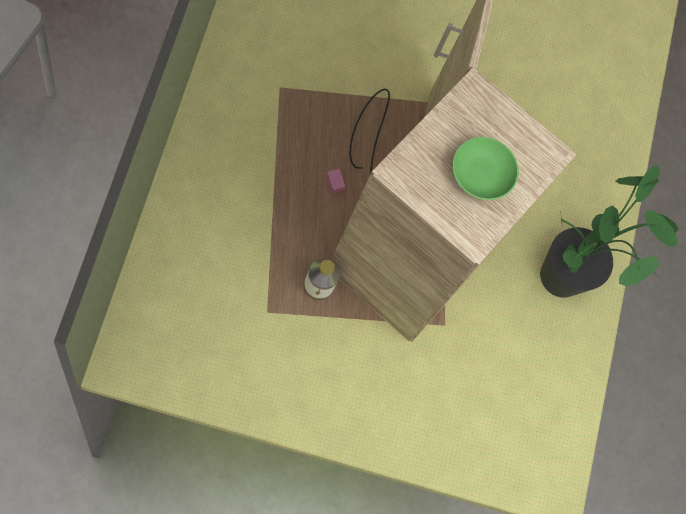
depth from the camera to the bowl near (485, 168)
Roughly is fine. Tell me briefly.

2m.

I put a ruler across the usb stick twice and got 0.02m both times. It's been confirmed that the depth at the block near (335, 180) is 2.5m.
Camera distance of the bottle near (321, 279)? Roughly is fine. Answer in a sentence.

The camera is 2.3m from the bottle near (321, 279).

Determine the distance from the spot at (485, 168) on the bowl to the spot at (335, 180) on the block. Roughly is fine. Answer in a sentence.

It comes to 0.6m.

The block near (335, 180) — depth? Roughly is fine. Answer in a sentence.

It's 2.5m, as stated.

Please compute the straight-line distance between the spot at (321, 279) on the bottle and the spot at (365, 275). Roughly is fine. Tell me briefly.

Straight line: 0.1m.

